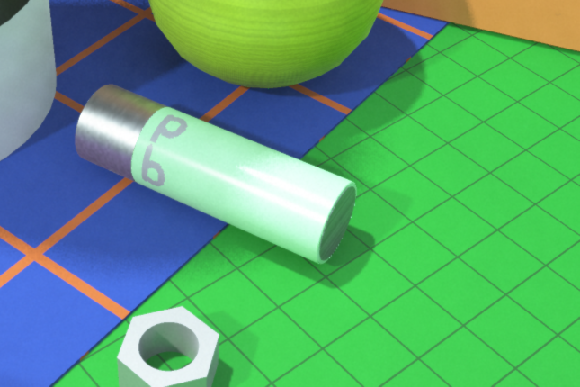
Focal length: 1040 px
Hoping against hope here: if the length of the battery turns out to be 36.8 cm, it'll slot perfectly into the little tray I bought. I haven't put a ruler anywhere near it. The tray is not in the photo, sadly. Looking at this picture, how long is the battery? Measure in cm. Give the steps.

Depth ~ 25.7 cm
Opposite edges: (79, 117), (346, 227)
Size in pixels = sqrt((346 - 79)**2 + (227 - 117)**2) = 289 px
True size = depth * size in pixels / focal length = 25.7 * 289 / 1040 = 7.1 cm
